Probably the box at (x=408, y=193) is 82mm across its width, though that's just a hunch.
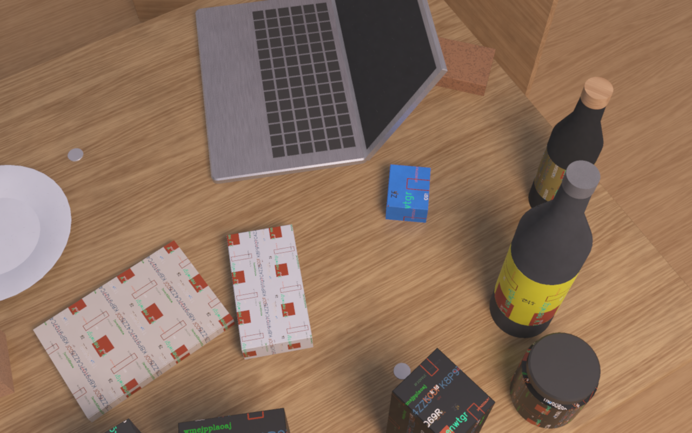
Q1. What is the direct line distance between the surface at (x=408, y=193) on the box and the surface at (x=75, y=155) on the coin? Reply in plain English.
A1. As the crow flies, the surface at (x=408, y=193) on the box to the surface at (x=75, y=155) on the coin is 452mm.

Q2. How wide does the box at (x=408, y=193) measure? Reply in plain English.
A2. In reality, the box at (x=408, y=193) is 52mm wide.

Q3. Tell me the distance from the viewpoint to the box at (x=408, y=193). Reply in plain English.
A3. The camera is separated from the box at (x=408, y=193) by 1017mm.

